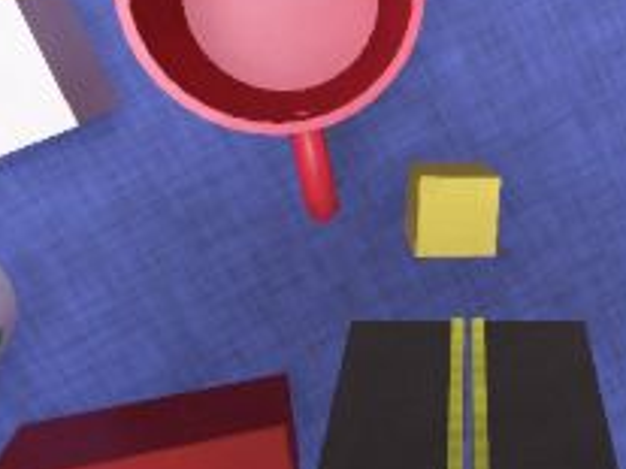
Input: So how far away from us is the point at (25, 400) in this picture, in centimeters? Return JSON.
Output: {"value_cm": 33.7}
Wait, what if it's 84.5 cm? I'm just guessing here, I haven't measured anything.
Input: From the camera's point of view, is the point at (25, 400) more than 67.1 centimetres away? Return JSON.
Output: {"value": false}
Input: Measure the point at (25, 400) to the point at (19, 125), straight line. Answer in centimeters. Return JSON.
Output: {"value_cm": 13.2}
